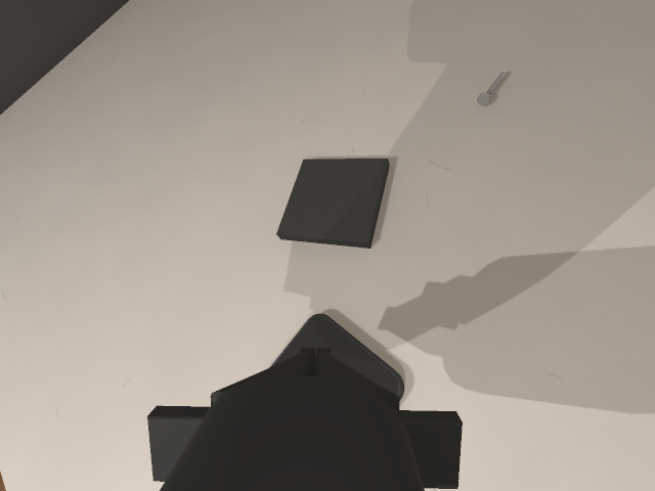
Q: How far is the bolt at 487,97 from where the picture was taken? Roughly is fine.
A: 23 centimetres
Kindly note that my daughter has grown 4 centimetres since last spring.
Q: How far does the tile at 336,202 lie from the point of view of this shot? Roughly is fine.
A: 24 centimetres
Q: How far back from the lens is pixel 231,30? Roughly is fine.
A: 43 centimetres
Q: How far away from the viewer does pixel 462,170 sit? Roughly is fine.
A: 22 centimetres
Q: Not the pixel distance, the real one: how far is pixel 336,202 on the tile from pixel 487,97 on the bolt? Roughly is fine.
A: 13 centimetres
